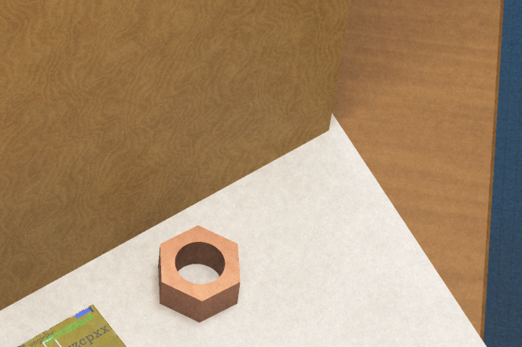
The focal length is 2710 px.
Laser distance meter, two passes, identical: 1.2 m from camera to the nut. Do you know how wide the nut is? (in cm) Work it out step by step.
Distance from the camera ≈ 120.0 cm, as given
Endpoints: (159, 275), (239, 272)
Apparent size = sqrt((239 - 159)^2 + (275 - 272)^2) = 80 px
Physical size = distance from the camera * apparent size / focal length = 120.0 * 80 / 2710 = 3.5 cm
